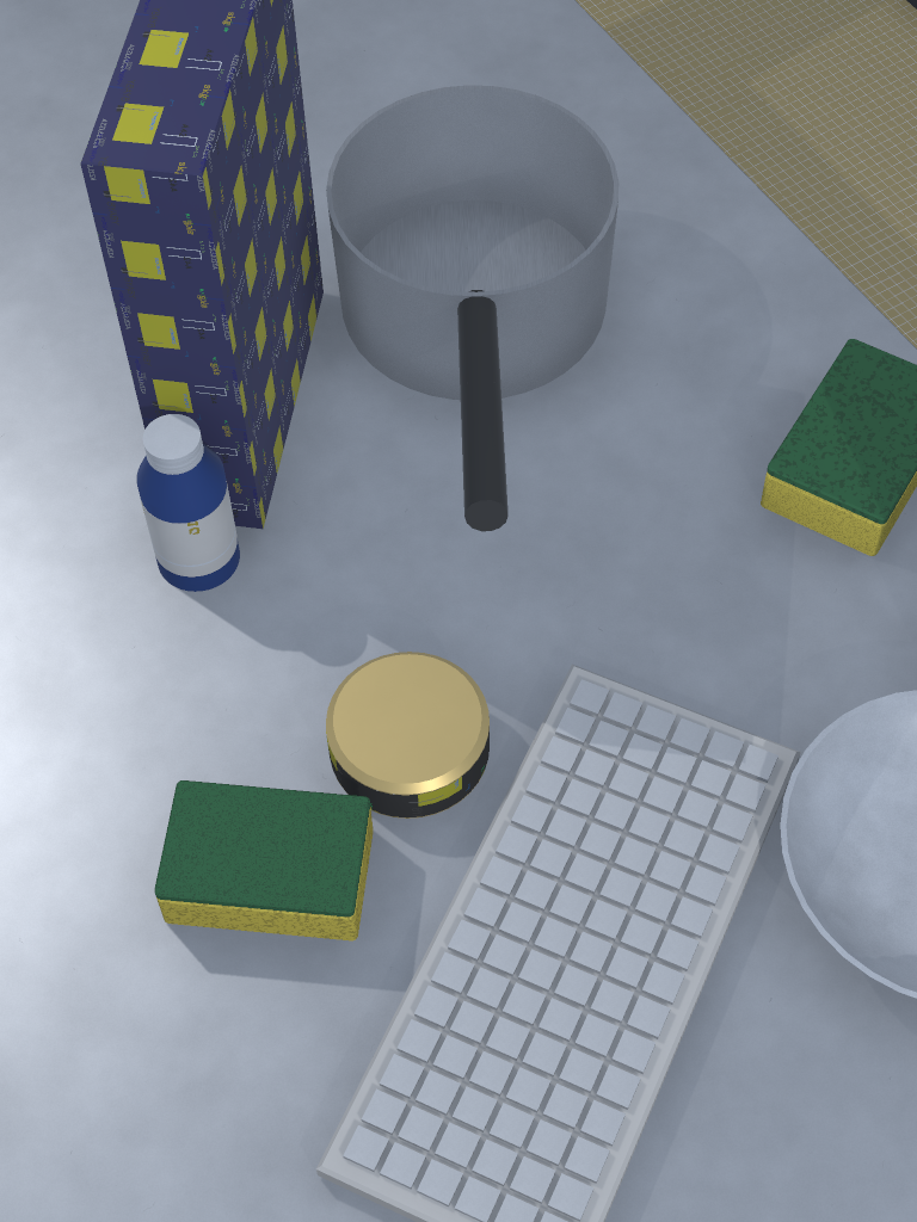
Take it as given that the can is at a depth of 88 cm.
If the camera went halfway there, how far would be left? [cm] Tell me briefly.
It works out to 44 centimetres.
